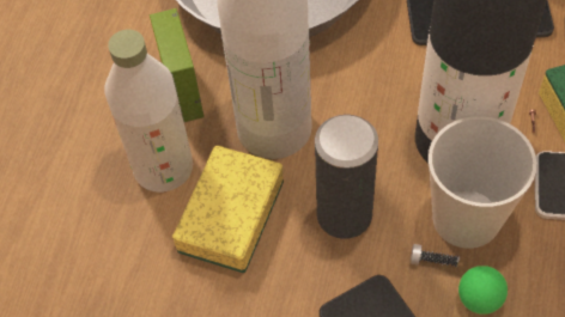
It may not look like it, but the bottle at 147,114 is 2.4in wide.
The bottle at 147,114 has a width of 2.4in.
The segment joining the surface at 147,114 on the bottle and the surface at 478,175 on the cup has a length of 12.9in.
